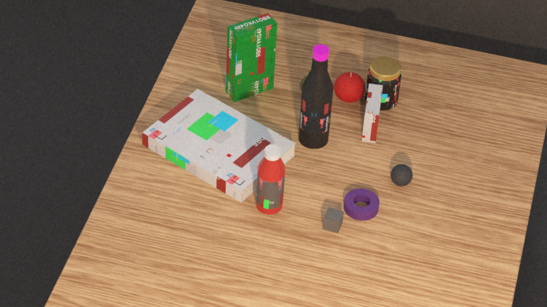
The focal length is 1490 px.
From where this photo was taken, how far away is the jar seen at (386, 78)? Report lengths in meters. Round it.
3
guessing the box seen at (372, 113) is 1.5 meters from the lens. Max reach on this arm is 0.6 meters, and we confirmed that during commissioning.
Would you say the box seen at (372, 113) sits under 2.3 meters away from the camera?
no
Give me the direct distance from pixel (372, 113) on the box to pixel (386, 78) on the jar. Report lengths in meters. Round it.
0.1
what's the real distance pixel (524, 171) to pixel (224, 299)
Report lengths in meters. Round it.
0.7
